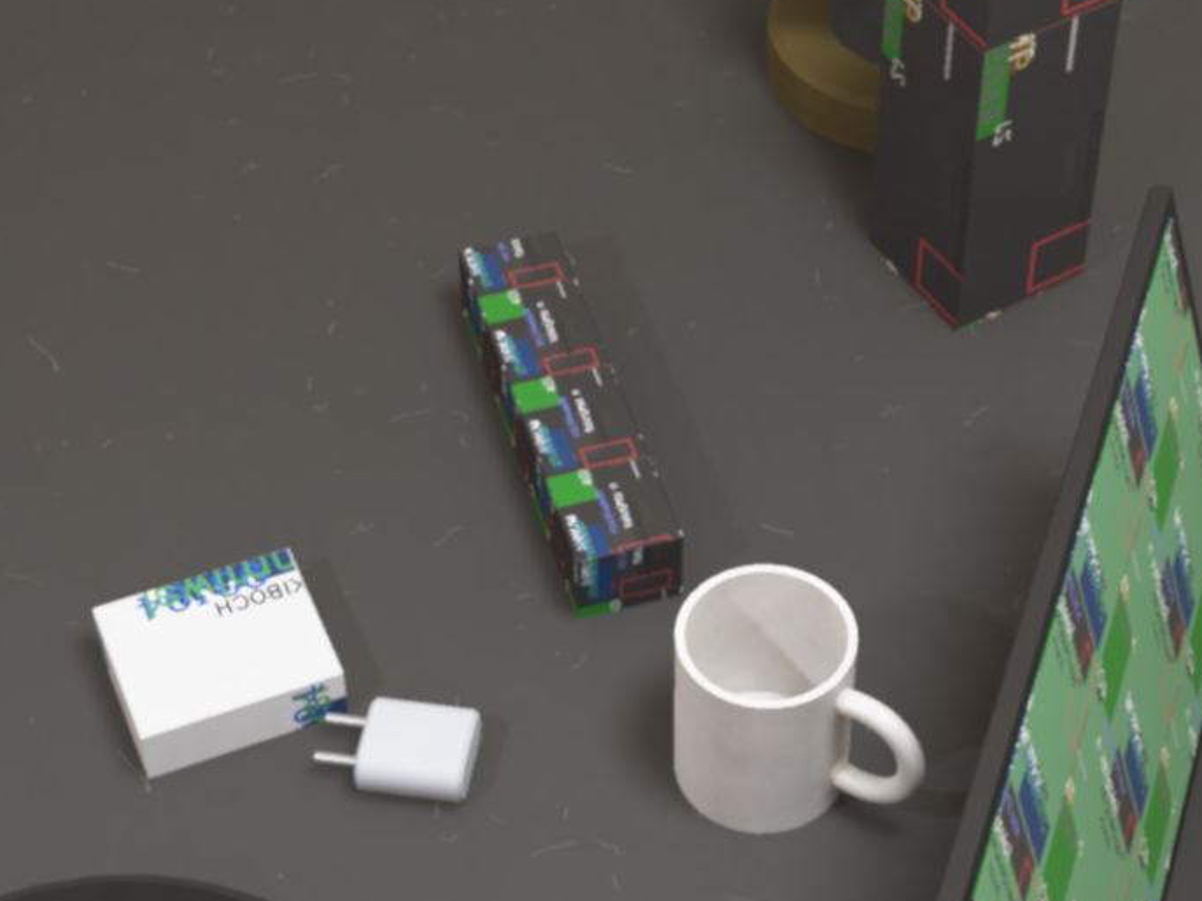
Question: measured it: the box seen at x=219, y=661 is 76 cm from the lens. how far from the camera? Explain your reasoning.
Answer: Distance = 76.0 cm (your figure)
There's nothing to calculate: the depth is 76.0 cm.
